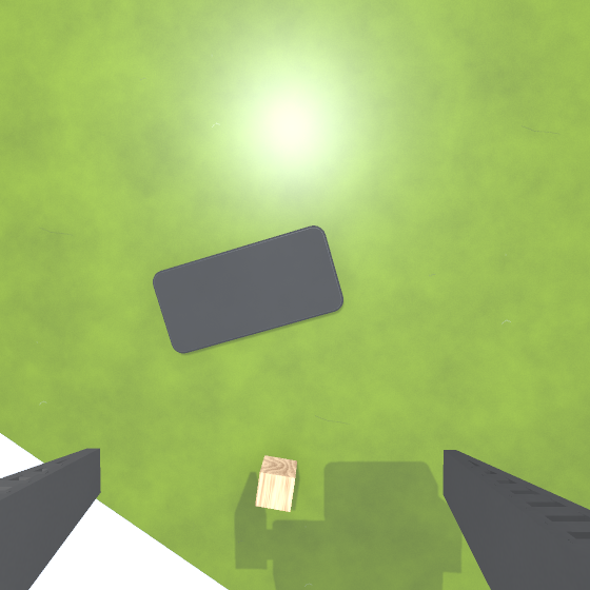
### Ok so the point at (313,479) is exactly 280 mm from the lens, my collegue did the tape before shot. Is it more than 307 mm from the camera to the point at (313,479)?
Nope

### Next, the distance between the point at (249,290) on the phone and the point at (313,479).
136 mm

